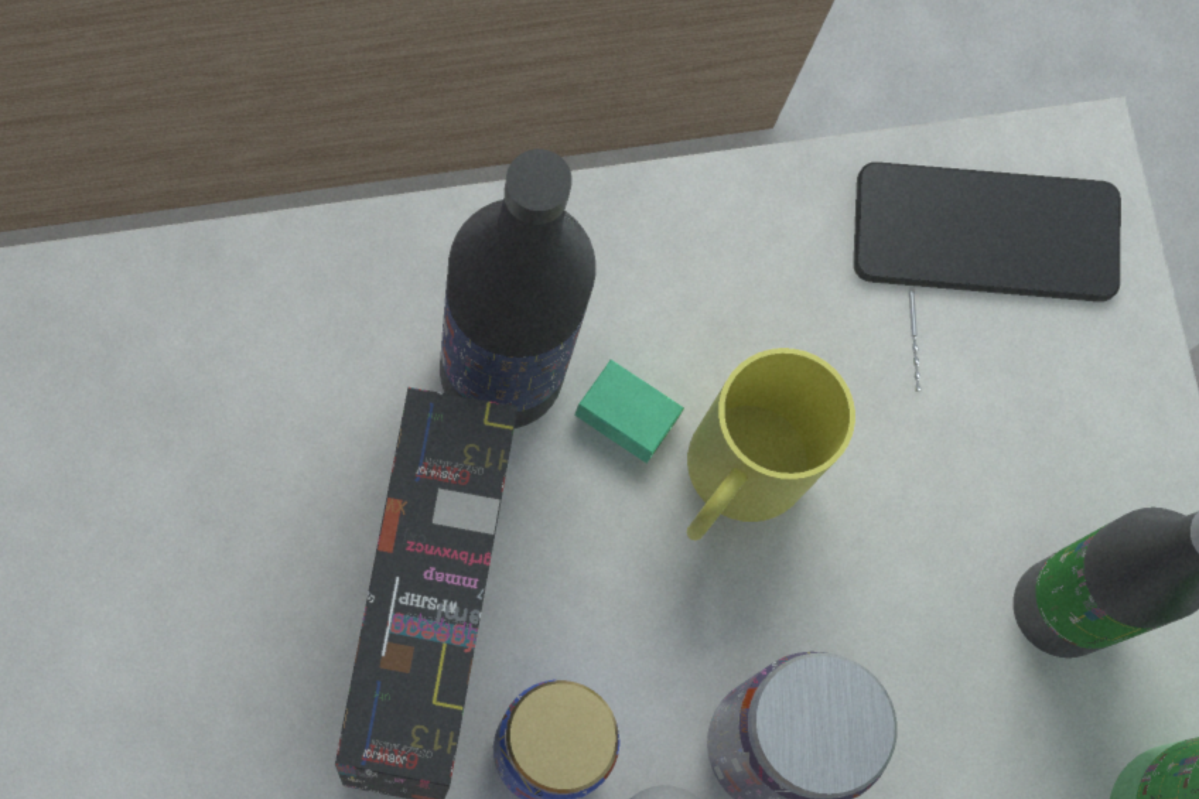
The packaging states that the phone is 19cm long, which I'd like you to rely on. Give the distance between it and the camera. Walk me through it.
Real size = 19.0 cm, as given
Opposite edges: (856, 220), (1120, 242)
Size in the image = √((1120 - 856)² + (242 - 220)²) = 265 px
Focal length ≈ 1860 px
Depth = focal length · real size / size in the image = 1860 · 19.0 / 265 = 133.4 cm
